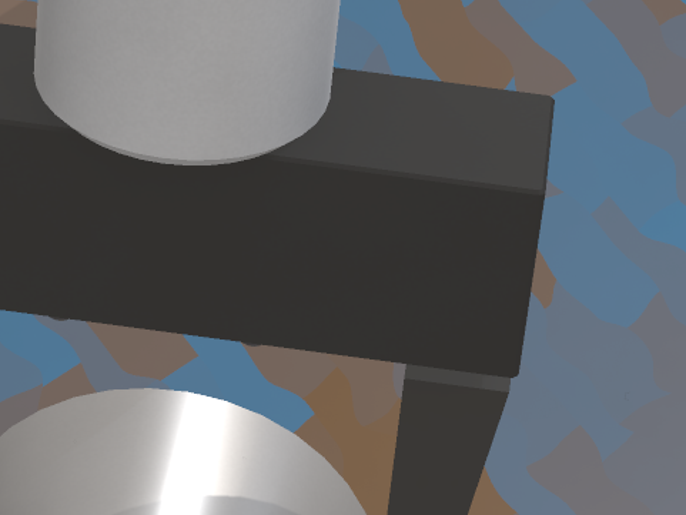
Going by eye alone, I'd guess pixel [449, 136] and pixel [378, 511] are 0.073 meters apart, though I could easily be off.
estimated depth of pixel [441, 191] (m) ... 0.635
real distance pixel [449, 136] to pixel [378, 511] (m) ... 1.257
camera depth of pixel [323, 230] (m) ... 0.642
